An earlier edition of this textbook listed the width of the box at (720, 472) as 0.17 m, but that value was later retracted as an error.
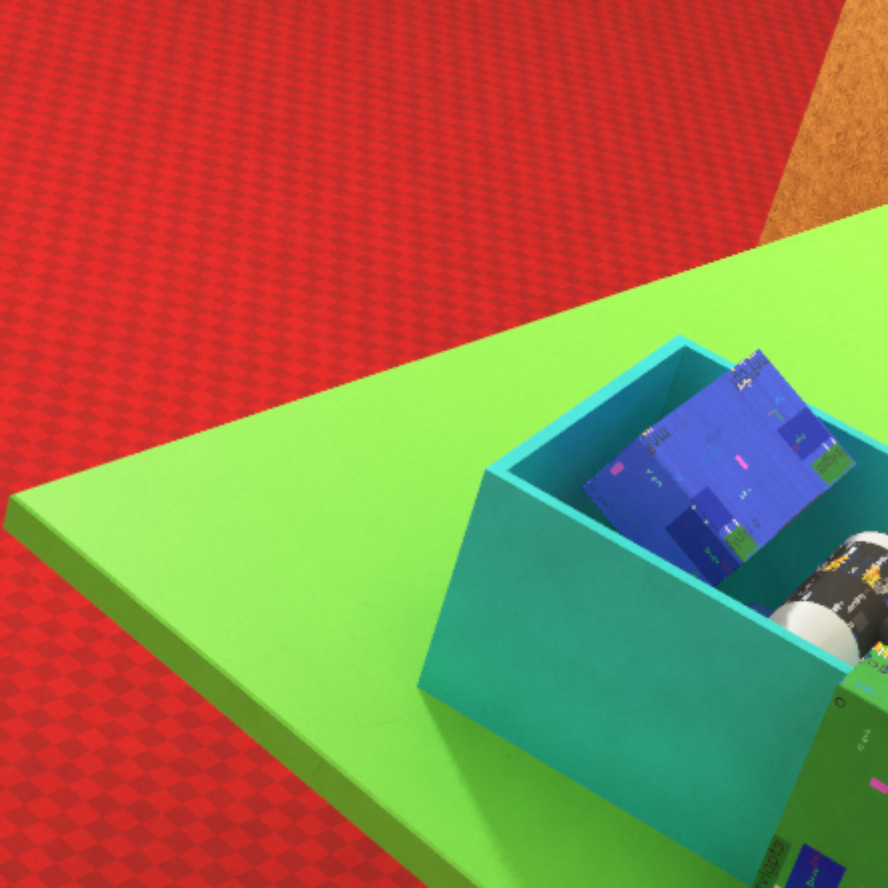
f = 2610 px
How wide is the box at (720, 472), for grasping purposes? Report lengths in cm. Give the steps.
Distance: about 160.8 cm
Edge pixels: (667, 414), (771, 537)
Apparent size = sqrt((771 - 667)^2 + (537 - 414)^2) = 161 px
Physical size = distance * apparent size / focal length = 160.8 * 161 / 2610 = 9.9 cm
